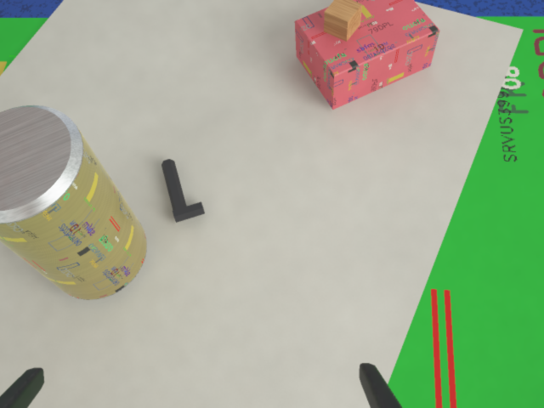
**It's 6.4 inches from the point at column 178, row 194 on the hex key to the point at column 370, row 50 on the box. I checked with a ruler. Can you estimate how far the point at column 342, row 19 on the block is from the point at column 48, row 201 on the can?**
8.9 inches

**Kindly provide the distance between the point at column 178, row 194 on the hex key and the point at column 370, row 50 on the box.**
6.4 inches

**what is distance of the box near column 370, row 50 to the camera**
15 inches

